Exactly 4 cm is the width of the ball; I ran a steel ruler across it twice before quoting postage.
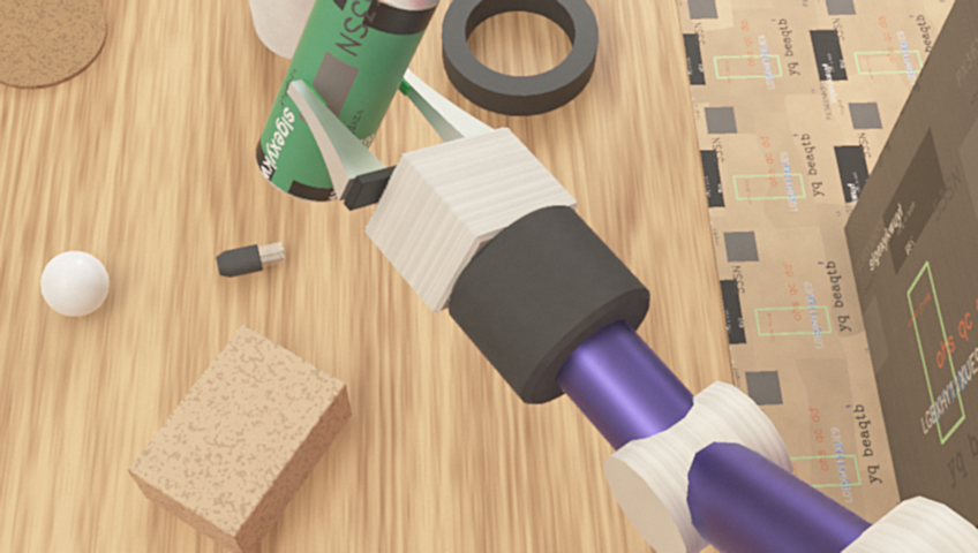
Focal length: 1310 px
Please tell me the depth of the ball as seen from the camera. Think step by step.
Actual size ≈ 4.0 cm (your figure)
Edges: (42, 283), (107, 283)
Size in the image = 107 - 42 = 65 px
Depth = focal length × actual size / size in the image = 1310 × 4.0 / 65 = 80.6 cm
